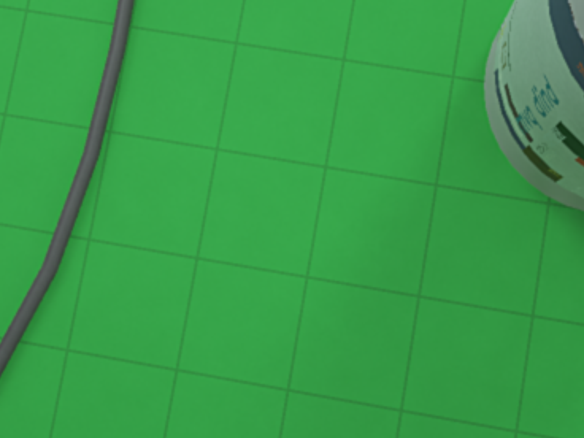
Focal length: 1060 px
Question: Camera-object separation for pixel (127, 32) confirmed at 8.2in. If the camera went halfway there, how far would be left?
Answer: 4.1in.

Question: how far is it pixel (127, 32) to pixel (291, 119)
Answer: 1.5in.

